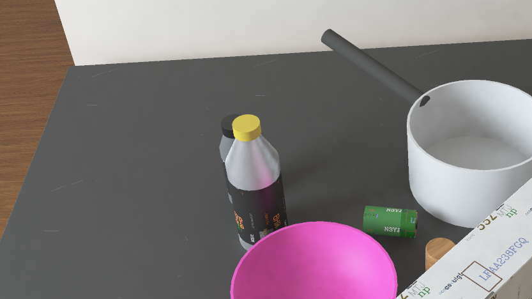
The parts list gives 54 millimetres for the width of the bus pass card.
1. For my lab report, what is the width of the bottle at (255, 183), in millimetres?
58 millimetres
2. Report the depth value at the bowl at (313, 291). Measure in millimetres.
927 millimetres
